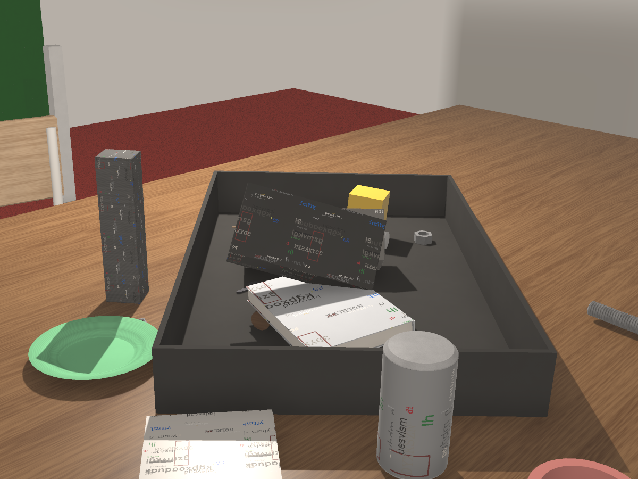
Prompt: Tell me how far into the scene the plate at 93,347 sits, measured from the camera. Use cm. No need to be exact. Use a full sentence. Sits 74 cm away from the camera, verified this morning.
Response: The camera sees the plate at 93,347 at a depth of 74 cm.

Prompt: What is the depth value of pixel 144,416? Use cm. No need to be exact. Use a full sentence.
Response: The z-distance from the camera to pixel 144,416 is 65 cm.

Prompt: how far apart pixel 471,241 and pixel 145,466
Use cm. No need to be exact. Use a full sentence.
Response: The direct distance between pixel 471,241 and pixel 145,466 works out to 50 cm.

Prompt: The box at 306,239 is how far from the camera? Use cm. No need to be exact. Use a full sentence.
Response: The depth of the box at 306,239 is 77 cm.

